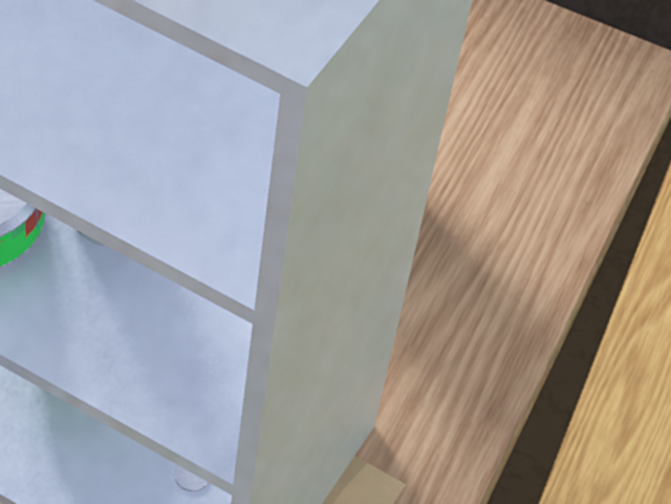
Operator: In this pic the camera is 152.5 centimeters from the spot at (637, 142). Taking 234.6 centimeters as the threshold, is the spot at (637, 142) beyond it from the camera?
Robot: no
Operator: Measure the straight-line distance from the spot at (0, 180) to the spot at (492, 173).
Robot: 59.9 centimeters
